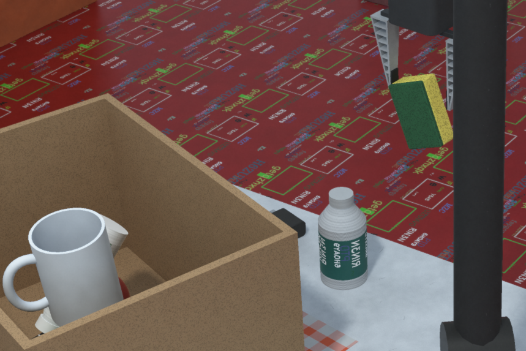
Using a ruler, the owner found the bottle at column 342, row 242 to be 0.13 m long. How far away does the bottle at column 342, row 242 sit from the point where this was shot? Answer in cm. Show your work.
Physical size ≈ 13.0 cm, as given
Endpoints: (341, 187), (344, 289)
Apparent size = √((344 − 341)² + (289 − 187)²) = 102 px
Focal length ≈ 1290 px
Depth = focal length × physical size ÷ apparent size = 1290 × 13.0 ÷ 102 = 164.4 cm
